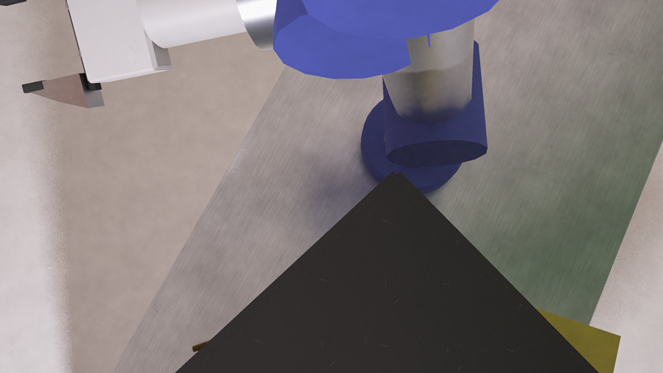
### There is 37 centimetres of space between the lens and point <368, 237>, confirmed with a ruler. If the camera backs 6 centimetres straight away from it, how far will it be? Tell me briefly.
It works out to 43 centimetres.

